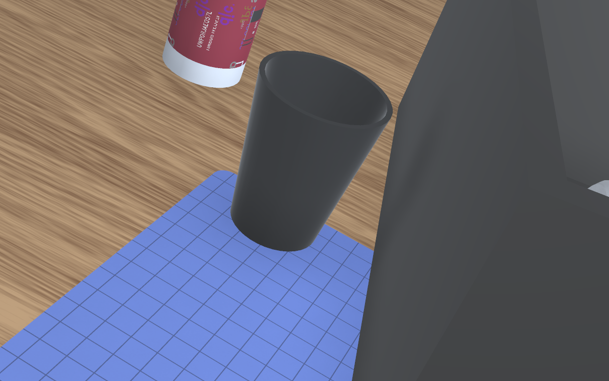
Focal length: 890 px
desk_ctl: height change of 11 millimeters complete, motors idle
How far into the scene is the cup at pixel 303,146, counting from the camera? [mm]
428 millimeters
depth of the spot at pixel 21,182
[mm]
450 millimeters
